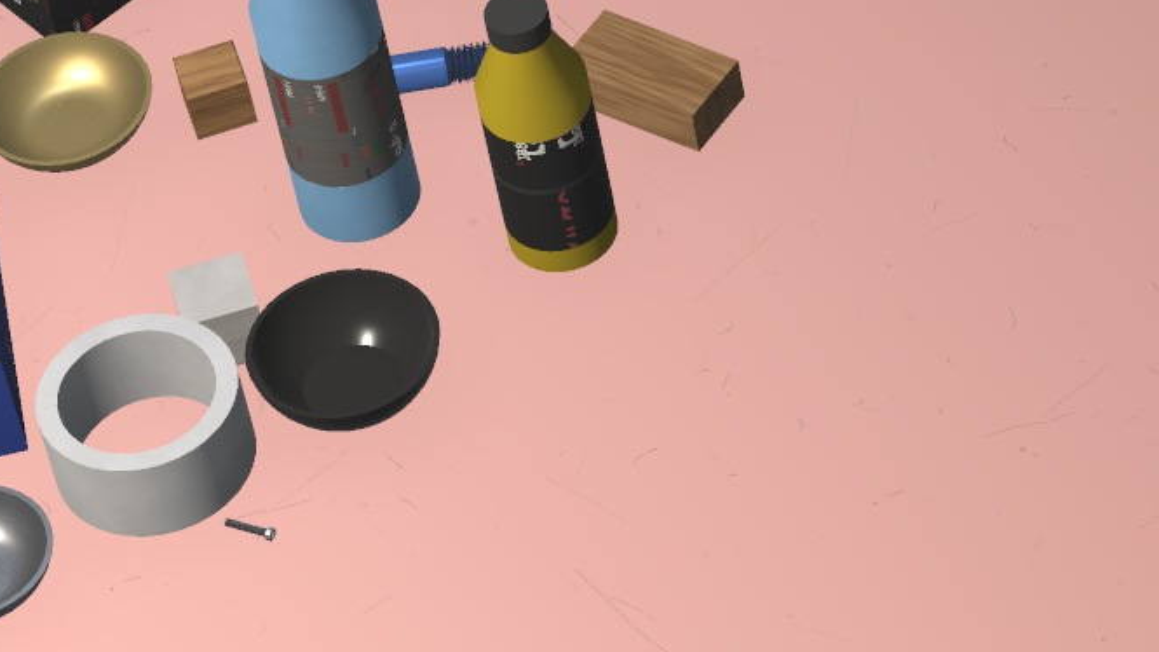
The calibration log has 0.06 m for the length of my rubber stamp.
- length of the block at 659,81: 0.08 m.
